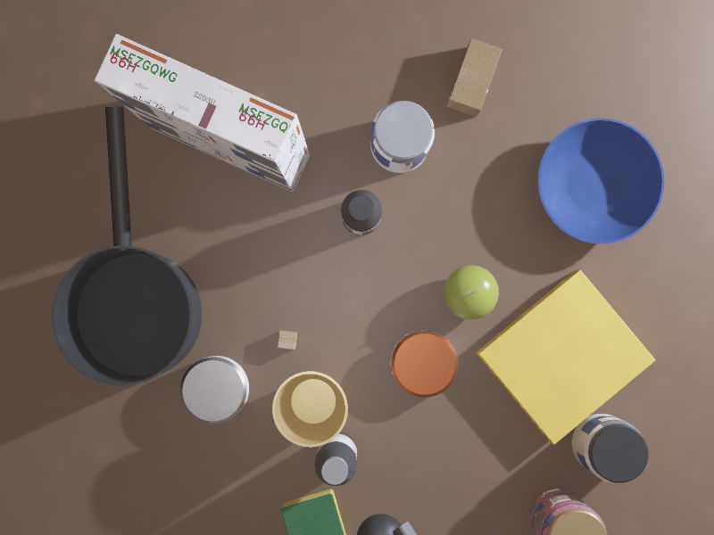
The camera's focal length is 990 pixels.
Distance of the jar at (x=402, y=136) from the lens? approx. 1.188 m
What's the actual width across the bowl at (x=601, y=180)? approx. 0.159 m
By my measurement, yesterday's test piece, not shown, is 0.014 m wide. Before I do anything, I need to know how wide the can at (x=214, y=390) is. approx. 0.087 m
